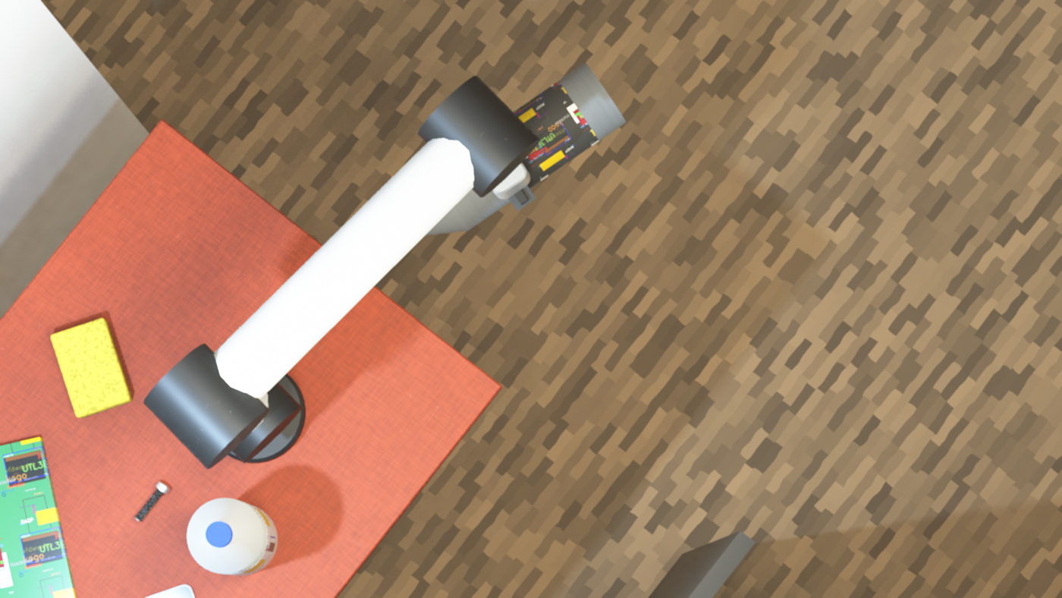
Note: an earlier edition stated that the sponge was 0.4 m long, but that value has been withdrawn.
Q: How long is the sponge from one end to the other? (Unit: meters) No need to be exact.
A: around 0.1 m
